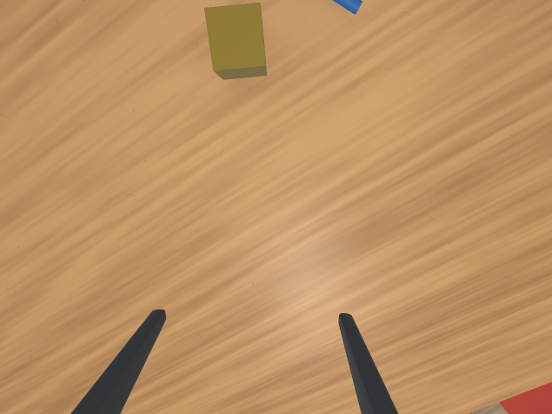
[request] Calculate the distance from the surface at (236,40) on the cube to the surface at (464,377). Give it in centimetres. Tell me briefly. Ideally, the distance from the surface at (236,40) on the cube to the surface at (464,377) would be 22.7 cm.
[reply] Straight line: 28.4 cm.
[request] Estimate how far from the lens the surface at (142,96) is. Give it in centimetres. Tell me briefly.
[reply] 13.7 cm, roughly.
